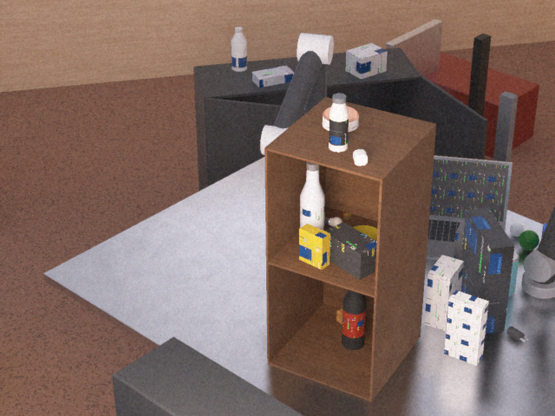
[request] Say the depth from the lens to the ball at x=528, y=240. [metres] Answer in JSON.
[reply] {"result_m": 3.37}
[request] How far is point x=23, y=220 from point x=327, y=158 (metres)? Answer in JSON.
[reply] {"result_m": 2.98}
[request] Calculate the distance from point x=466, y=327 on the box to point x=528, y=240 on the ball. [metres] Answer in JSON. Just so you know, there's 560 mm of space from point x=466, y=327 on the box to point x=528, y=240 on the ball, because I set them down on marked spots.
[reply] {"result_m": 0.56}
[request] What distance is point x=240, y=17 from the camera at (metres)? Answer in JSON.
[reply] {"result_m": 6.5}
